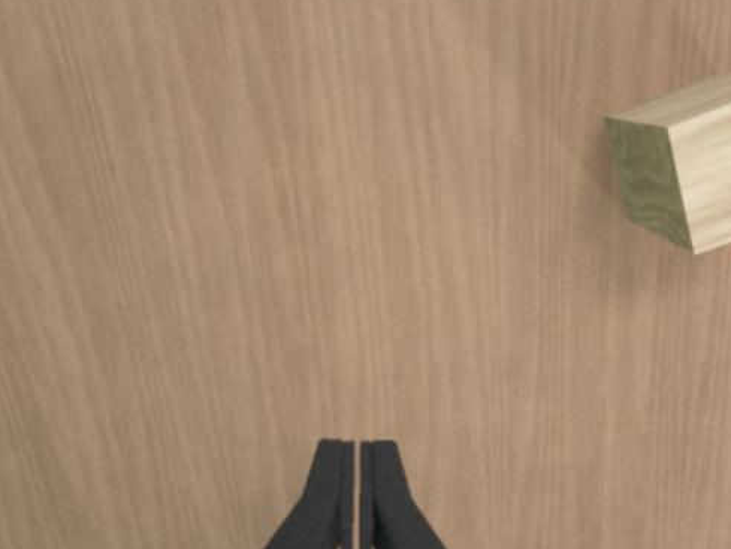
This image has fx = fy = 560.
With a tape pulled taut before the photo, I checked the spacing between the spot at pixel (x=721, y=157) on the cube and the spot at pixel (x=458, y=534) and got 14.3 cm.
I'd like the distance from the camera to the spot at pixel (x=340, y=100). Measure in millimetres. 144mm
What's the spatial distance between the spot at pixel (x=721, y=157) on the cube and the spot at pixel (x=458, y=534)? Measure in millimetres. 143mm
